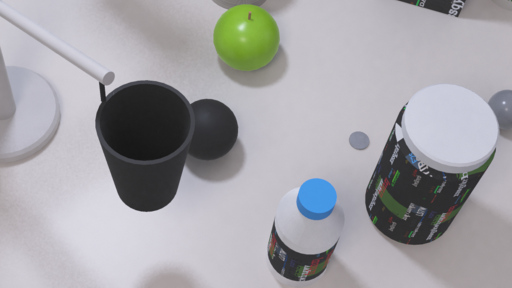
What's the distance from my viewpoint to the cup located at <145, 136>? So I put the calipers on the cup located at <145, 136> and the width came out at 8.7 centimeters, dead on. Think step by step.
Physical size = 8.7 cm (from the question)
Endpoints: (106, 159), (194, 128)
Apparent size = √((194 − 106)² + (159 − 128)²) = 93 px
Focal length ≈ 890 px
Depth = focal length × physical size / apparent size = 890 × 8.7 / 93 = 83.3 cm
